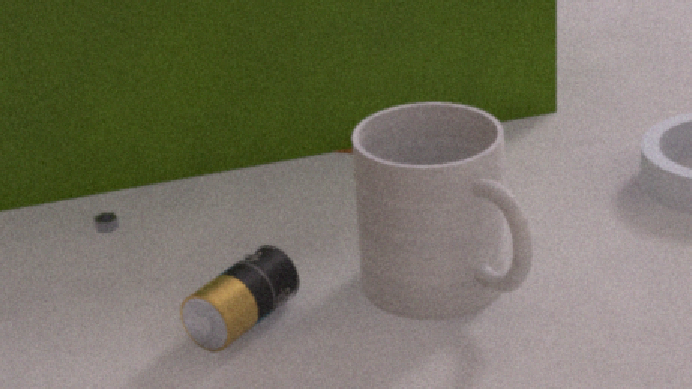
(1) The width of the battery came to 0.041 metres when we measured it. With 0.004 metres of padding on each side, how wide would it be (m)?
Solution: 0.049
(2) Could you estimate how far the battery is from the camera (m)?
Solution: 1.121
